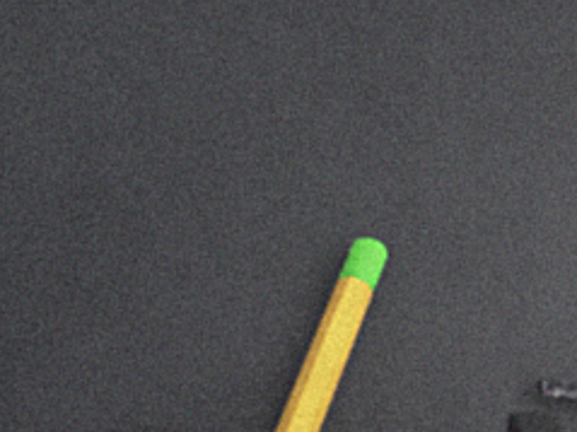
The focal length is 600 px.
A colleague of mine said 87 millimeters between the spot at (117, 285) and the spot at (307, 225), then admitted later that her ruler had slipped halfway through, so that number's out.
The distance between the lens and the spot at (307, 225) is 197 millimeters.
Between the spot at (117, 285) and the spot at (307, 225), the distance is 62 millimeters.
